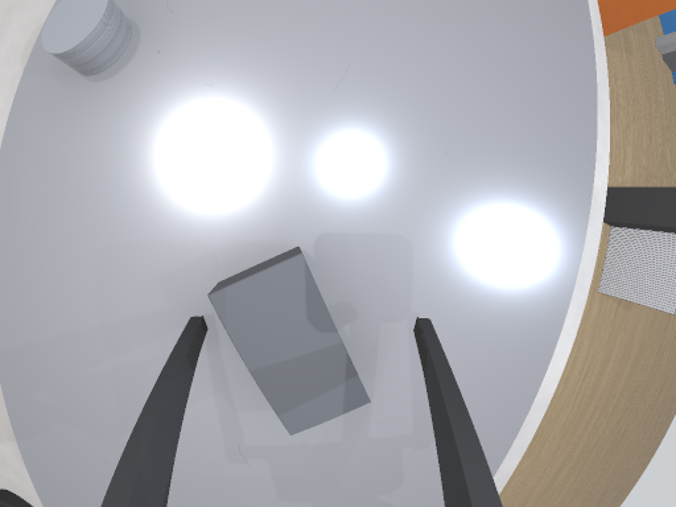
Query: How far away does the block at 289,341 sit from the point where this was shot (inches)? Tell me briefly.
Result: Estimated at 4.9 inches.
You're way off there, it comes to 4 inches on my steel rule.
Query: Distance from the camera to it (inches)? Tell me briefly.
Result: Using the given value, 4 inches.
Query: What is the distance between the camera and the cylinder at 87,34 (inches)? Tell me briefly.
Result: That's 2.7 inches.
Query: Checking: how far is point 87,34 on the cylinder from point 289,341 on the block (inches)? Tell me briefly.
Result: 5.3 inches
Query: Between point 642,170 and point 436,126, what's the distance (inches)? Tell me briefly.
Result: 59.8 inches
